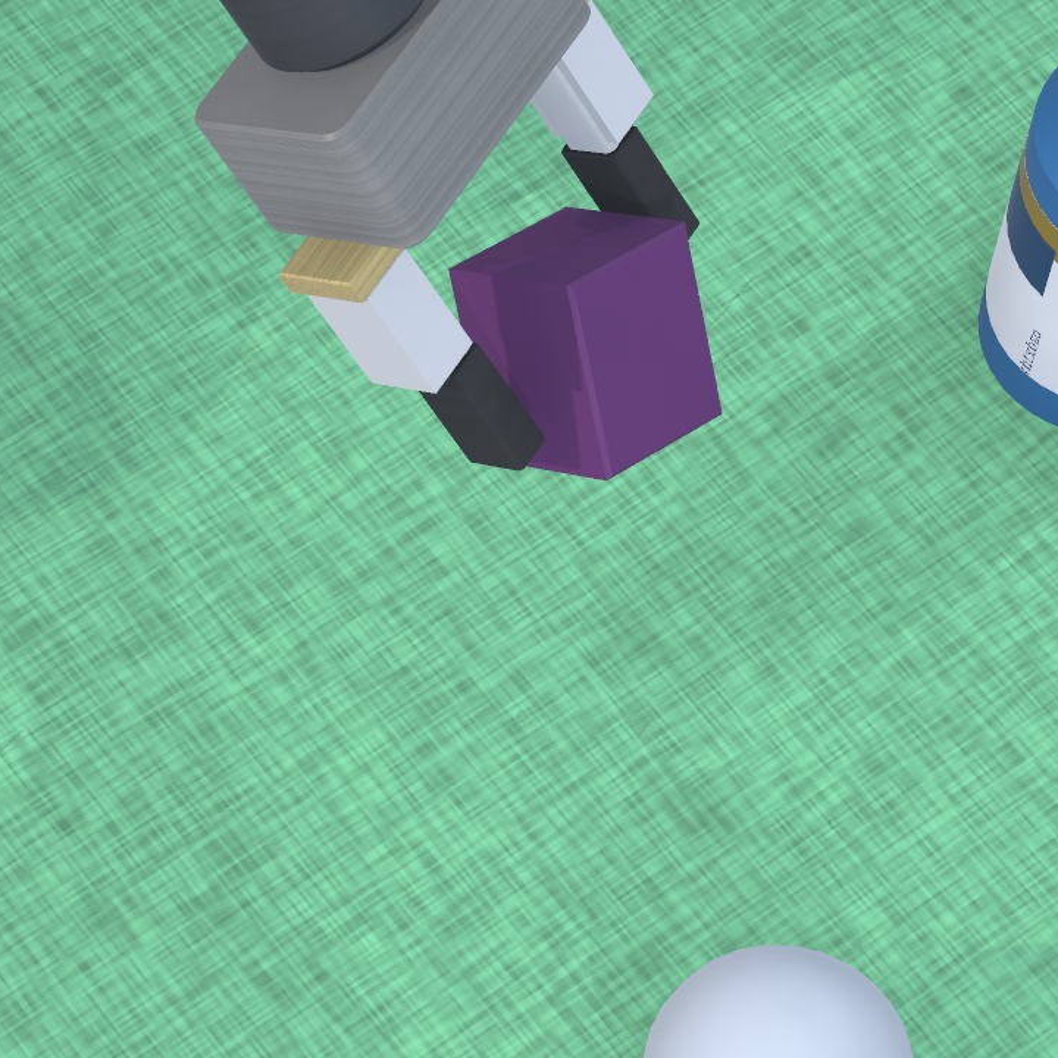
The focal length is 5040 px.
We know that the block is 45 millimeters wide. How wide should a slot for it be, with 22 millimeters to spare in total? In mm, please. 67 millimeters
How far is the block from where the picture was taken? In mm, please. 1056 millimeters
